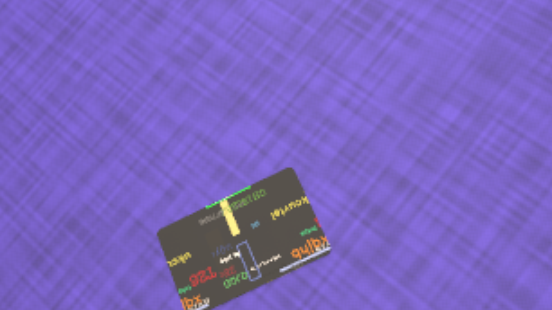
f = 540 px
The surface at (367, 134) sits 29.9 cm from the camera.
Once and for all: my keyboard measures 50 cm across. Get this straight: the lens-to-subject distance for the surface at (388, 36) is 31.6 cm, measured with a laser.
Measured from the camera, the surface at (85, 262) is 30.9 cm away.
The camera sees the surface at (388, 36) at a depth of 31.6 cm.
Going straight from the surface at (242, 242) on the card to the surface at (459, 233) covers 11.4 cm.
